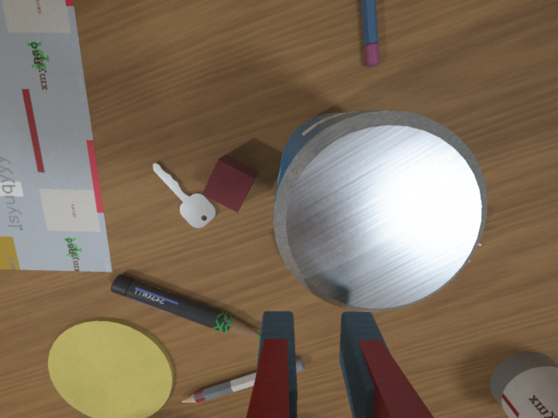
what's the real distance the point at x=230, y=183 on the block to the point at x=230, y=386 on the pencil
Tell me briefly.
I'd say 170 mm.
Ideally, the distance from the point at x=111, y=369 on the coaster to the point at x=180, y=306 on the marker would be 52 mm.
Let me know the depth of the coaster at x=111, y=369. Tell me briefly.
261 mm.
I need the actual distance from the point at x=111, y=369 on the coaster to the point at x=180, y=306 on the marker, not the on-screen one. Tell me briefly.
About 92 mm apart.
